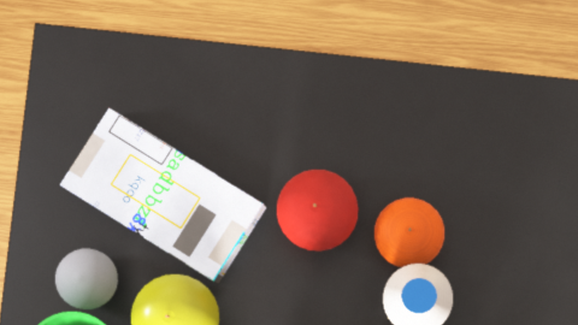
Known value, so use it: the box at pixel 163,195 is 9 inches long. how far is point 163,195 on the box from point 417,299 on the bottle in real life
14 inches
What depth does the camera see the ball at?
60 inches
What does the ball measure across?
3 inches
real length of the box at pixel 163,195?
9 inches
